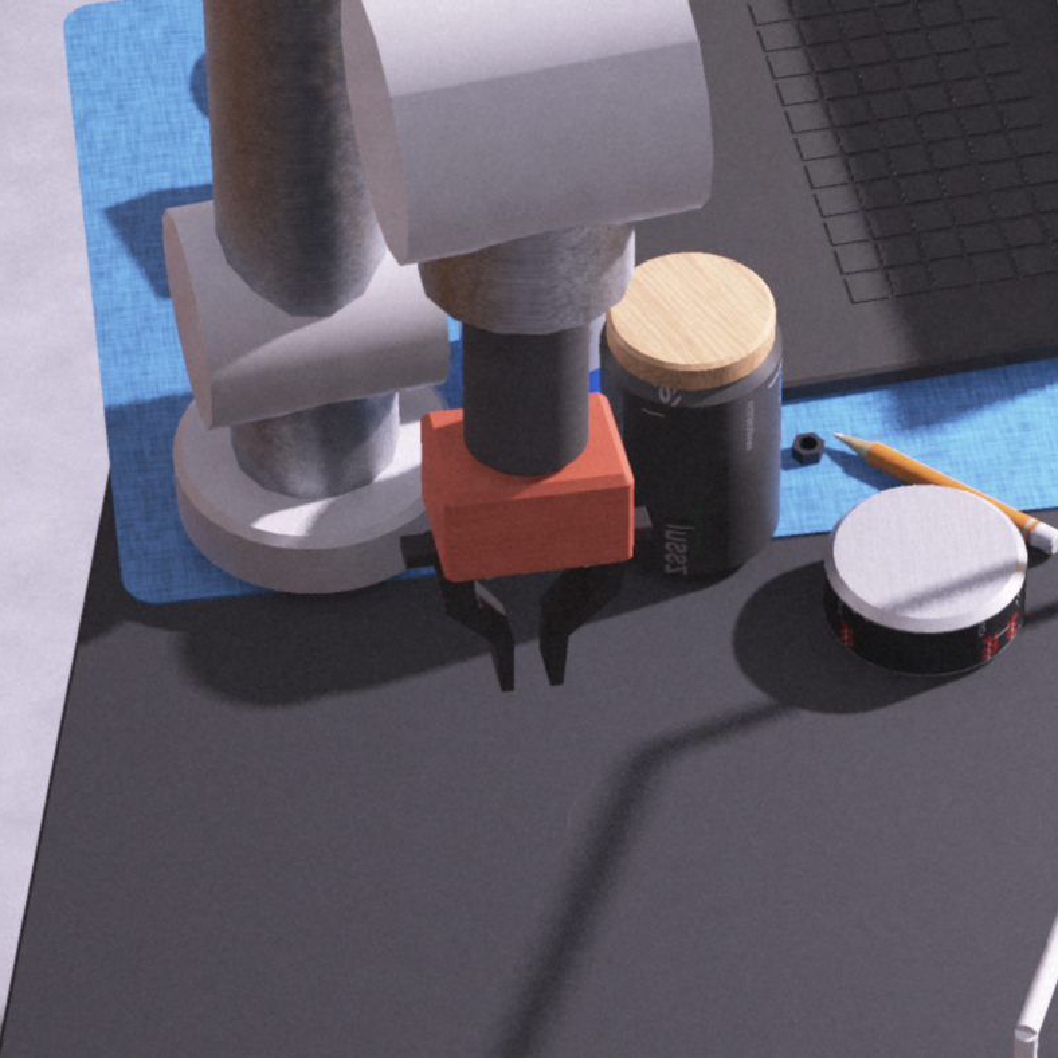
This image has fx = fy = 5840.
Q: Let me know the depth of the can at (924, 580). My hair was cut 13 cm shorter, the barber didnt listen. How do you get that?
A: Real span ≈ 8.3 cm
Endpoints: (825, 576), (1024, 585)
Apparent span = √((1024 - 825)² + (585 - 576)²) = 199 px
Depth = focal length · real span / apparent span = 5840 · 8.3 / 199 = 243.6 cm
